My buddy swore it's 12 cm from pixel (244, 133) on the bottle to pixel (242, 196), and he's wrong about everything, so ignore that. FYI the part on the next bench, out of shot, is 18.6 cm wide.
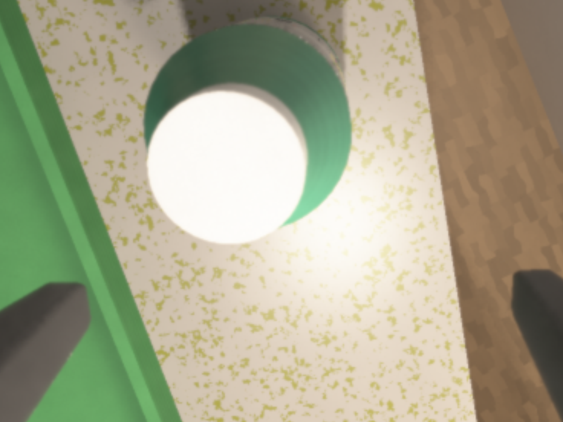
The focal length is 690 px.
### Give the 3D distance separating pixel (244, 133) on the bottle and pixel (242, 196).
1.2 cm.

